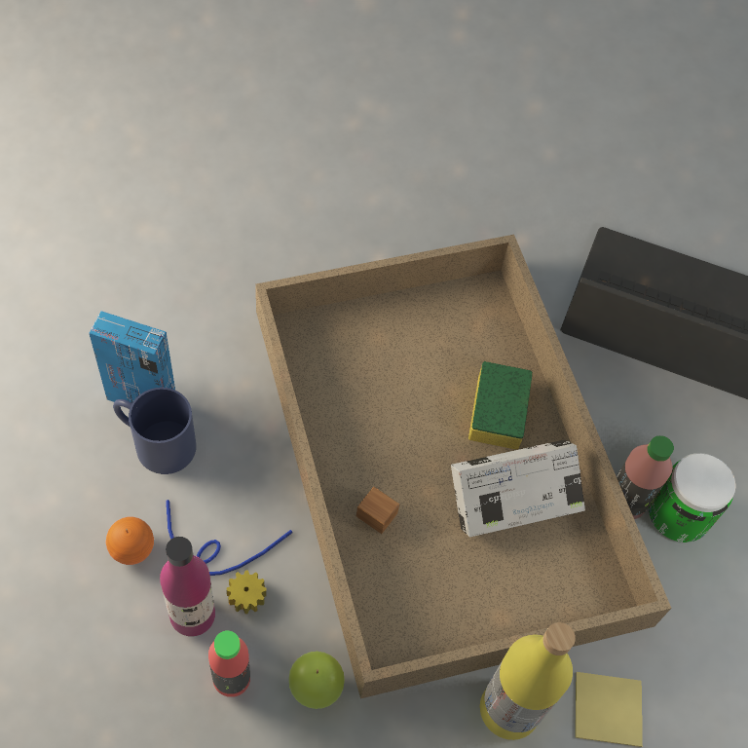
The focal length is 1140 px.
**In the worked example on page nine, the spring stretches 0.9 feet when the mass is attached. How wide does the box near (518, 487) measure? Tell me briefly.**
Approximately 0.3 feet.

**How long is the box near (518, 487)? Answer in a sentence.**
I'd say 0.6 feet.

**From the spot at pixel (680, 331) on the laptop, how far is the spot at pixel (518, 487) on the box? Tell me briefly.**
Approximately 1 foot.

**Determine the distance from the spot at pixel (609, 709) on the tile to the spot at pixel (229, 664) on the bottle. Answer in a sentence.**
I get 1.6 feet.

